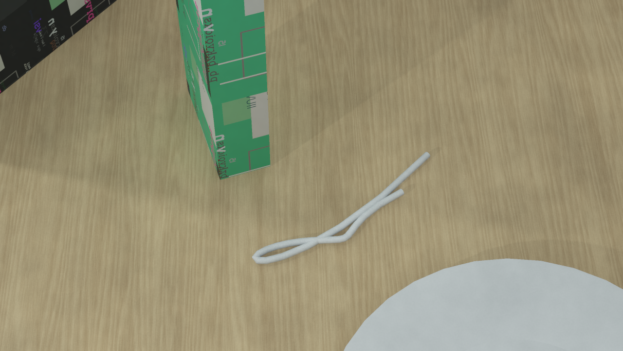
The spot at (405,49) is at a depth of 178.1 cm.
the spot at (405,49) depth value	178.1 cm
